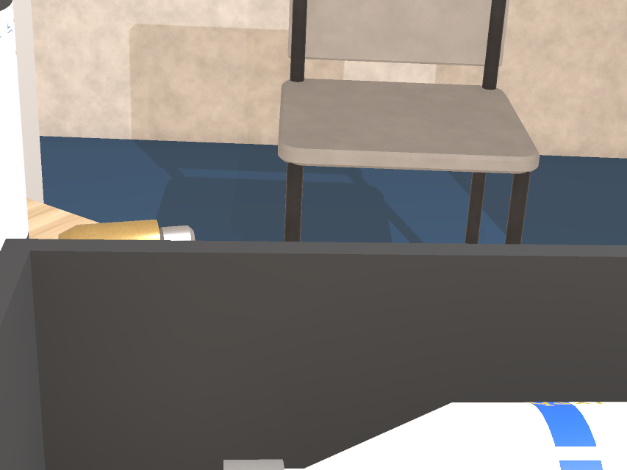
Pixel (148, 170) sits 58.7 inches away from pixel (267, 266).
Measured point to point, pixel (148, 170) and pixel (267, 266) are 58.7 inches apart.
